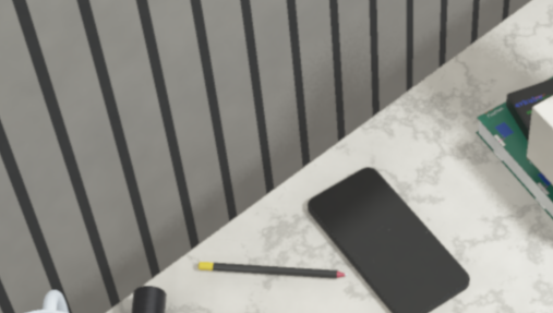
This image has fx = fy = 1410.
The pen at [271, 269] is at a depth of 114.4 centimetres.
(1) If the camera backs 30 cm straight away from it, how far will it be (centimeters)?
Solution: 144.4 cm
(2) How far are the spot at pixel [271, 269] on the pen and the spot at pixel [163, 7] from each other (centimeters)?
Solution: 24.5 cm
